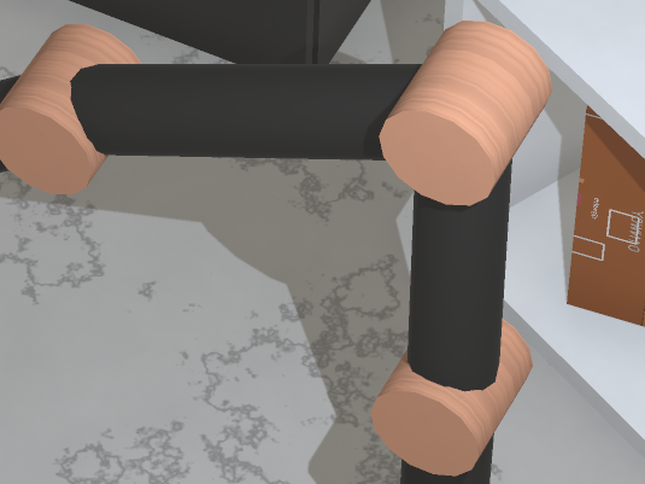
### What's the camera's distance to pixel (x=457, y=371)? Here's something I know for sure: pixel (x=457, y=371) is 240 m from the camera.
I think there's been a mix-up: it looks like 240 centimetres, not 240 m.

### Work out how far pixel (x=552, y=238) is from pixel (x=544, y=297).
4 centimetres

